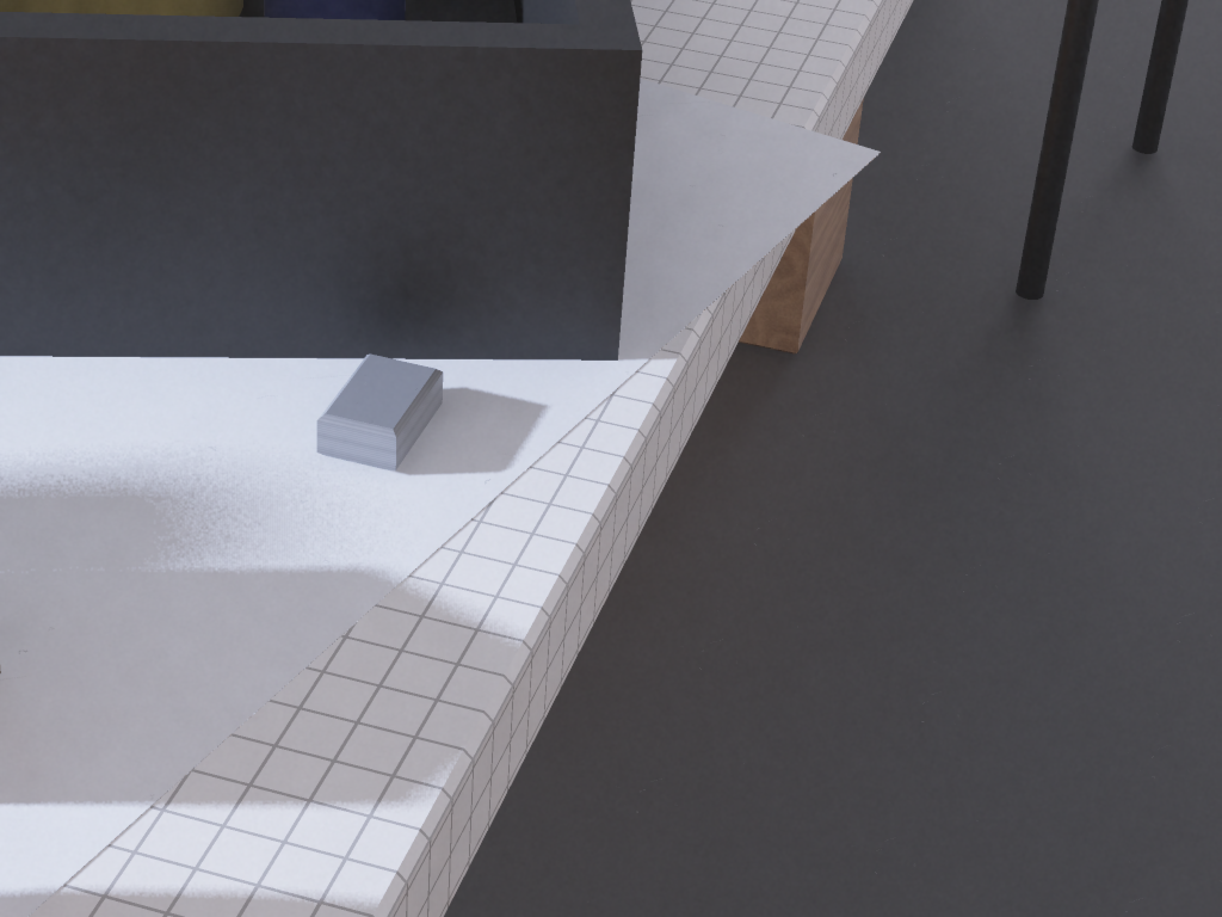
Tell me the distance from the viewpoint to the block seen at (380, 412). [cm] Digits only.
51.5

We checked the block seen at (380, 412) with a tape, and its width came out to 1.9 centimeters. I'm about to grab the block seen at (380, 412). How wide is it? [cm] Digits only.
1.9

